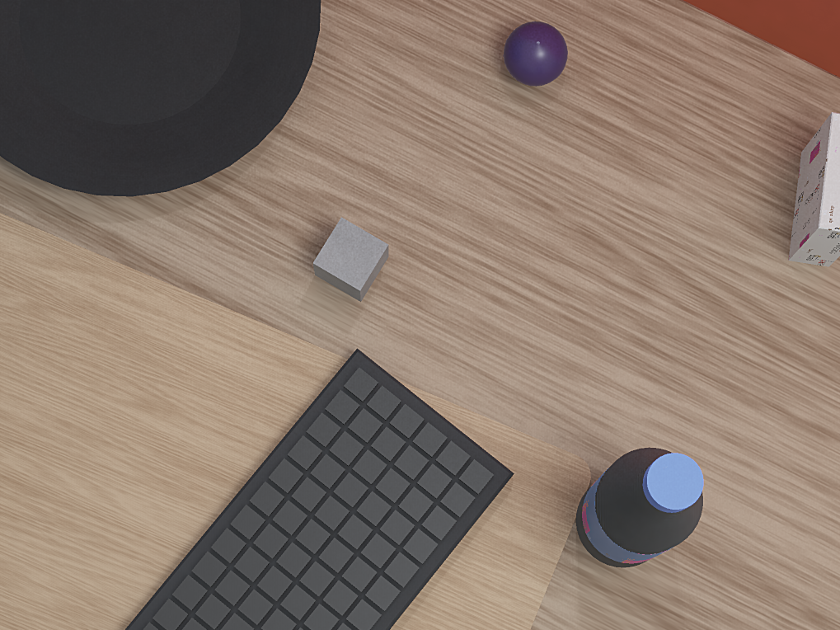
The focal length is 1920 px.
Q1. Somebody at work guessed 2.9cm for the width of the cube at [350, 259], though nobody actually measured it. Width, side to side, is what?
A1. 3.9cm

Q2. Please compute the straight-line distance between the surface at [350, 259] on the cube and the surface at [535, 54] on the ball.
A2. 18.2cm

